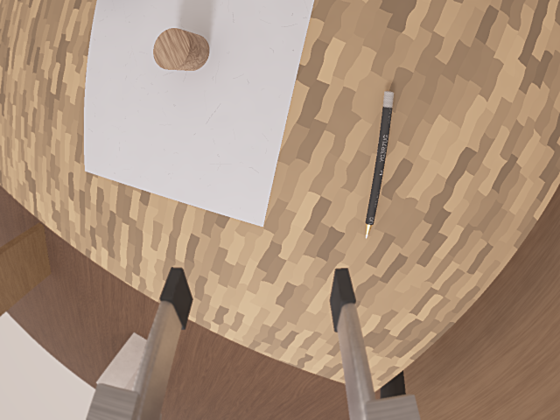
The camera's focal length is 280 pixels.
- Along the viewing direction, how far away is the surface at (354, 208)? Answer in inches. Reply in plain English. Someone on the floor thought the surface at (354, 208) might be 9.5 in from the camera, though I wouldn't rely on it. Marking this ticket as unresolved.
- The depth is 11 in.
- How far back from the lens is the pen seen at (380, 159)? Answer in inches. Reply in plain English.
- Its depth is about 9.7 in.
